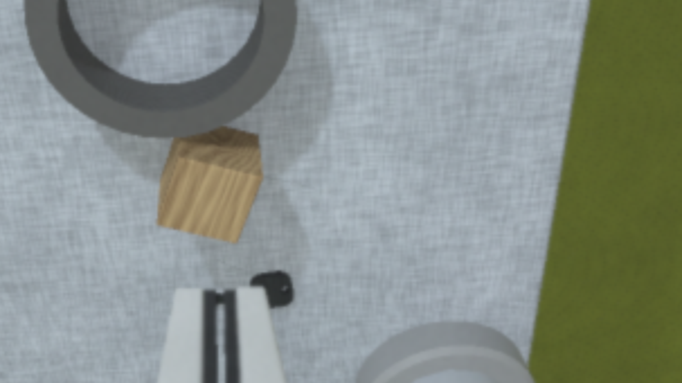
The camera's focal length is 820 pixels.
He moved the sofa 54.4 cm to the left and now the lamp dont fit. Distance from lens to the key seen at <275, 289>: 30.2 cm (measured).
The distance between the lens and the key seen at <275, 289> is 30.2 cm.
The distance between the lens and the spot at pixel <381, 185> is 28.5 cm.
